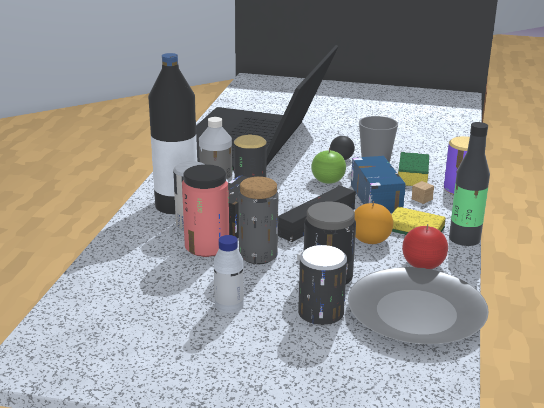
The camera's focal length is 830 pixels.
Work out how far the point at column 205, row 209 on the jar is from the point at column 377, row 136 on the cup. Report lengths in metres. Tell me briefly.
Roughly 0.52 m in a straight line.
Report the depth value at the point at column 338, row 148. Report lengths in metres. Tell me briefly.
1.87 m.
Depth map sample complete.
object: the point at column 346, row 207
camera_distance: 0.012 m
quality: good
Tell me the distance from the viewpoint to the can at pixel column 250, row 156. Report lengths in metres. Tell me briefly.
Around 1.66 m.
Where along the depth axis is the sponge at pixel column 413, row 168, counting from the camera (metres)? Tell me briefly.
Roughly 1.77 m from the viewpoint.
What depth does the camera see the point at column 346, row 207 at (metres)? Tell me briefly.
Roughly 1.4 m. The 0.012 m figure must have the wrong number or unit.
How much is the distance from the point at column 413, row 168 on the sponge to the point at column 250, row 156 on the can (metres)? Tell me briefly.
It's about 0.37 m.
